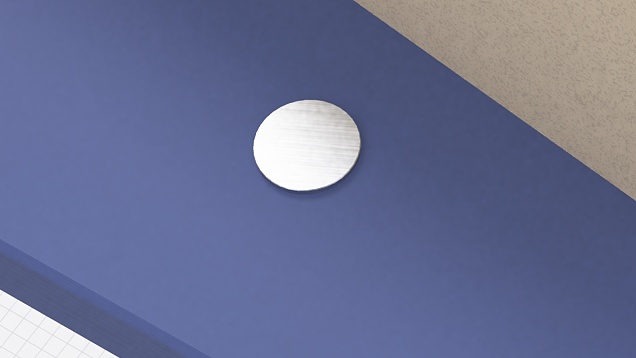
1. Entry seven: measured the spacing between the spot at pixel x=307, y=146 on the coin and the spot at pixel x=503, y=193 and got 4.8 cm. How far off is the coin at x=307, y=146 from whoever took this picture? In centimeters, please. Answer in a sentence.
It's 48.7 cm away.
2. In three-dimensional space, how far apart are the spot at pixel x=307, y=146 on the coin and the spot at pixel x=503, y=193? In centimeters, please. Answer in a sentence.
It comes to 4.8 cm.
